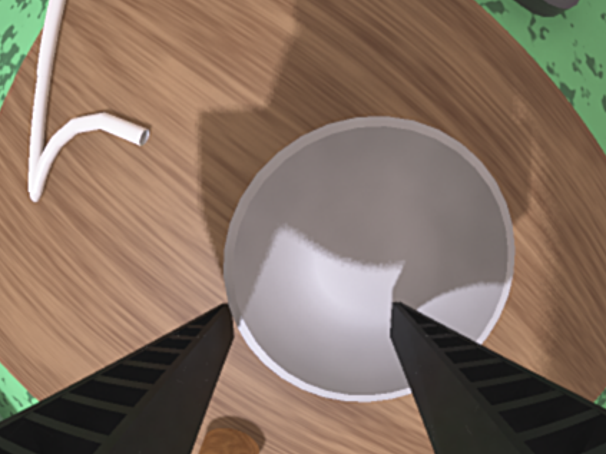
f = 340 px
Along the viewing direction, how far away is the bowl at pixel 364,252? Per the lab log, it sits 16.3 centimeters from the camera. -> It's 16.3 centimeters away.
